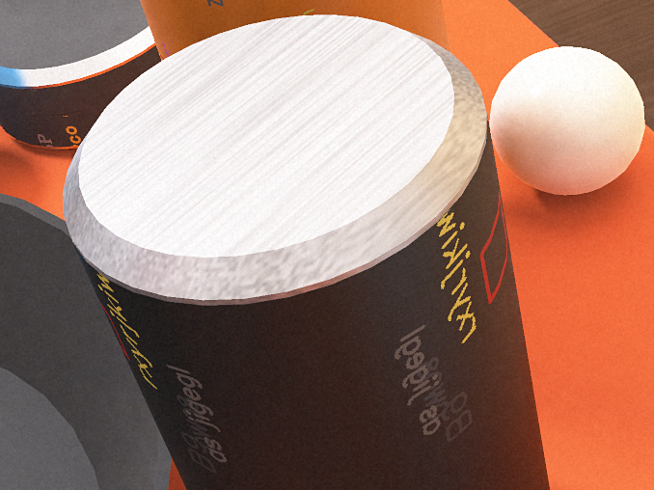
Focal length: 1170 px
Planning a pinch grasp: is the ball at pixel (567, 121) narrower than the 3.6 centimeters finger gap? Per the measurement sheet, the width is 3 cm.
yes
